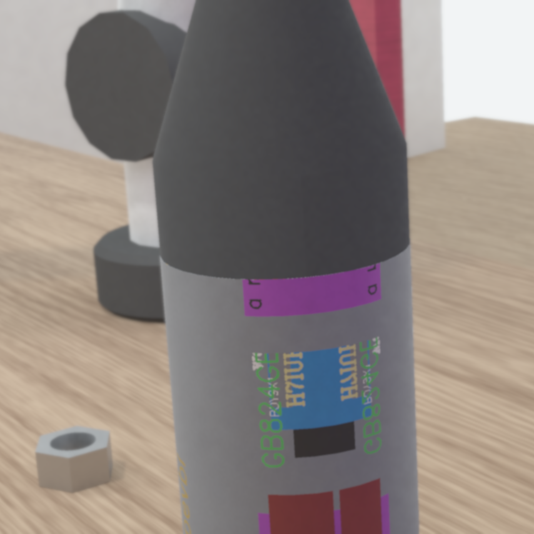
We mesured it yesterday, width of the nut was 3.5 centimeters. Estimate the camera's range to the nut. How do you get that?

True span ≈ 3.5 cm (as stated)
Opposite edges: (36, 463), (111, 455)
Span in the image = √((111 − 36)² + (463 − 455)²) = 75 px
Focal length ≈ 1270 px
Depth = focal length × true span ÷ span in the image = 1270 × 3.5 ÷ 75 = 59.3 cm
